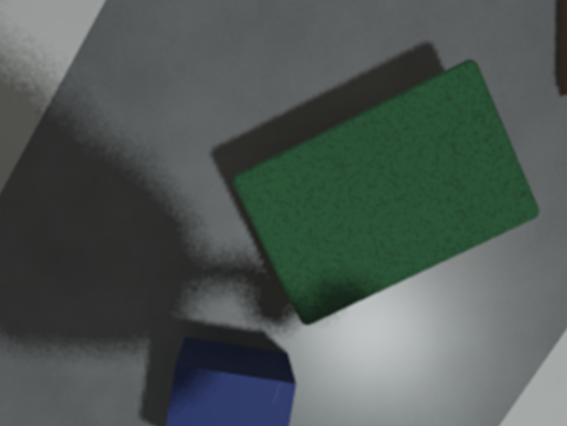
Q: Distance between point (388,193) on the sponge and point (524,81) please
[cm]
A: I get 7.7 cm.
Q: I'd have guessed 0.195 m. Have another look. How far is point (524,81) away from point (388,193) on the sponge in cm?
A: My estimate is 7.7 cm.
